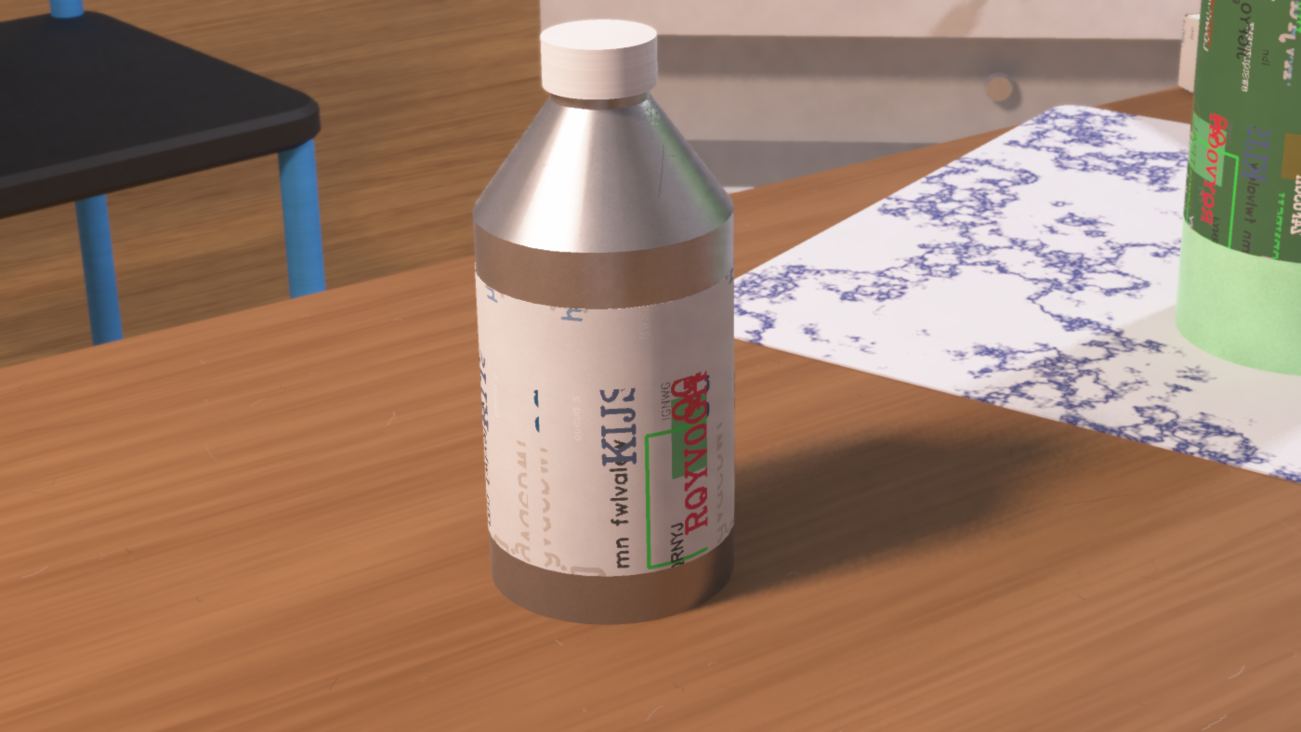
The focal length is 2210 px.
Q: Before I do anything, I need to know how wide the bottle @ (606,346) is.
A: 6.8 cm
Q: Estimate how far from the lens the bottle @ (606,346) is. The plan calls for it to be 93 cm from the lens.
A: 56.5 cm
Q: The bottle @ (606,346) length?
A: 16.1 cm
